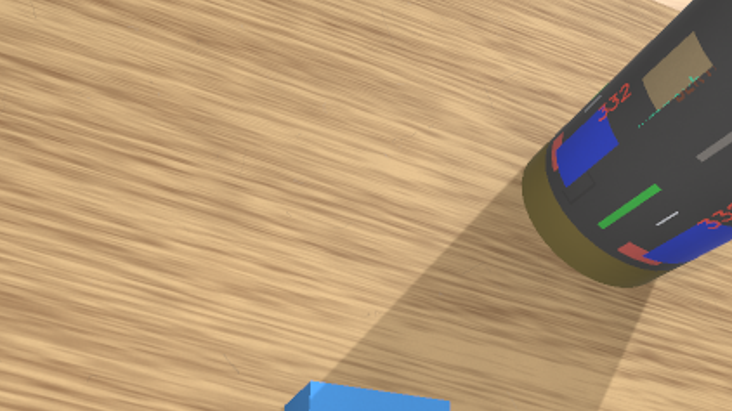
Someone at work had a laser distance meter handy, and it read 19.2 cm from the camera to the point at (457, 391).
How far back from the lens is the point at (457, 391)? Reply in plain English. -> The camera is 19.2 cm from the point at (457, 391).
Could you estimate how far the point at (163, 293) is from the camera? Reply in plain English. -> Depth: 17.1 cm.
